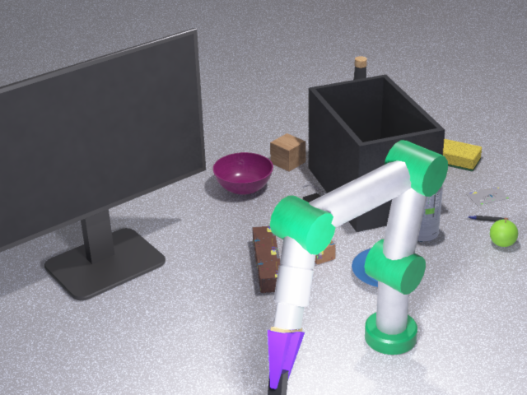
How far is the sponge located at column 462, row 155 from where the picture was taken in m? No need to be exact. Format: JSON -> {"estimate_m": 2.3}
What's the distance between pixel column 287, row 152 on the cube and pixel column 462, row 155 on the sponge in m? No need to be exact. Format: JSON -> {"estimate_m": 0.4}
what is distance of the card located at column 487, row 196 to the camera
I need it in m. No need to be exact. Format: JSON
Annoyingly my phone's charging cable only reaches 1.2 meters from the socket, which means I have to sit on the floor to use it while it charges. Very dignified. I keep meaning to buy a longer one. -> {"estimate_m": 2.2}
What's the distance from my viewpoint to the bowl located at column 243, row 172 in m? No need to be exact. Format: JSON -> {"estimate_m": 2.3}
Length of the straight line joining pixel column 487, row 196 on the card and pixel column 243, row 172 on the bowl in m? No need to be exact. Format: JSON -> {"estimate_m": 0.6}
